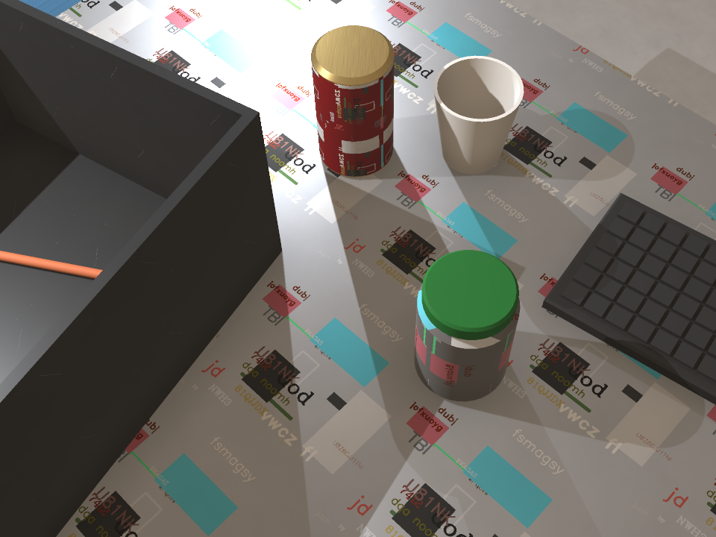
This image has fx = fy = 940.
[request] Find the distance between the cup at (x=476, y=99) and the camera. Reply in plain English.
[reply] About 82 centimetres.
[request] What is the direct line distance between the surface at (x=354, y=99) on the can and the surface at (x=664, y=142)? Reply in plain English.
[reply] They're about 29.5 centimetres apart.
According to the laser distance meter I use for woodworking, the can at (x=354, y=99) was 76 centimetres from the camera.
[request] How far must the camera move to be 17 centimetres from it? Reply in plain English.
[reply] Going by the figure you gave, it's 59 centimetres.
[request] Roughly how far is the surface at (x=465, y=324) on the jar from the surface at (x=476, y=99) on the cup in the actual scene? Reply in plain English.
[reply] I get 28.7 centimetres.
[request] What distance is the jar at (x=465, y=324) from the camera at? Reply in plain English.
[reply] It's 63.5 centimetres away.
